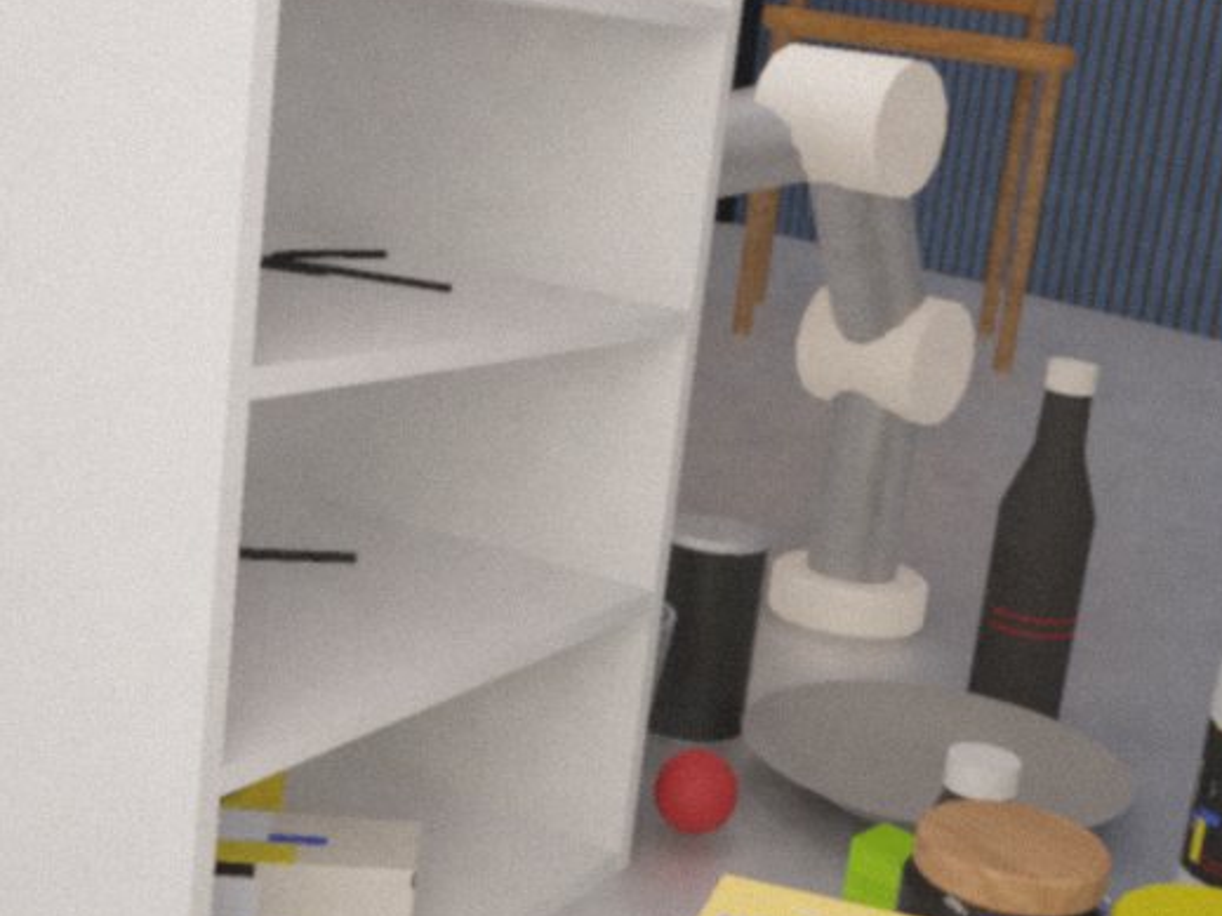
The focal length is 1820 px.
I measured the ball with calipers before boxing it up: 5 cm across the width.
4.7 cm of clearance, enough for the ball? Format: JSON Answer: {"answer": false}
